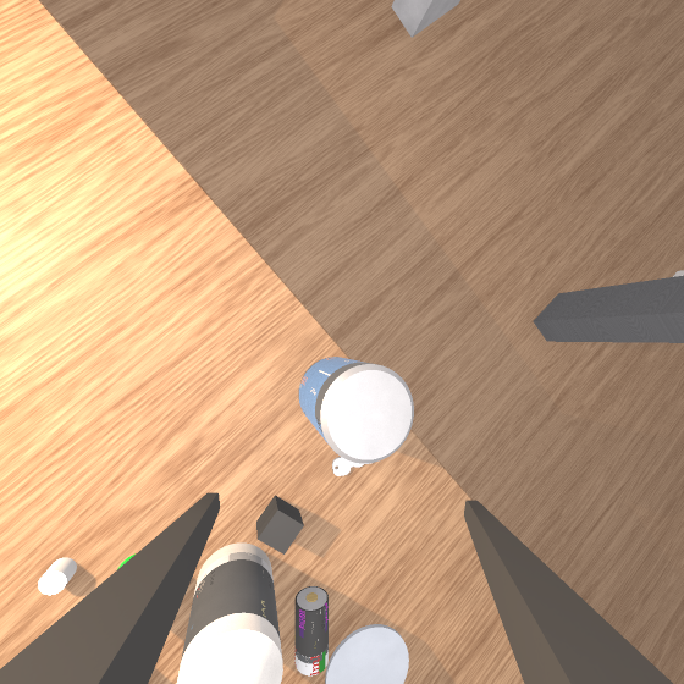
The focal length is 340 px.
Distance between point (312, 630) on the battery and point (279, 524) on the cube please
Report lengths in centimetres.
Close to 10.8 cm.
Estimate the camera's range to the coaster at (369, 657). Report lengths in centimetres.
It's about 36.1 cm away.
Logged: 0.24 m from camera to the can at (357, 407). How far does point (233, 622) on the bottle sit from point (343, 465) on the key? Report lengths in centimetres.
15.4 cm
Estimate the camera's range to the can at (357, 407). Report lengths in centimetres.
I'll go with the given 24 cm.
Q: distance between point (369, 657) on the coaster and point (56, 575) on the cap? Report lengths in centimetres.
31.1 cm
